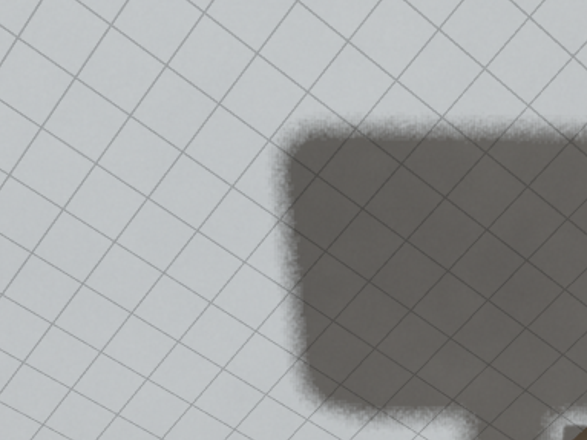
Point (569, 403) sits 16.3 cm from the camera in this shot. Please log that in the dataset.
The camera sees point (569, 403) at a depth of 16.3 cm.
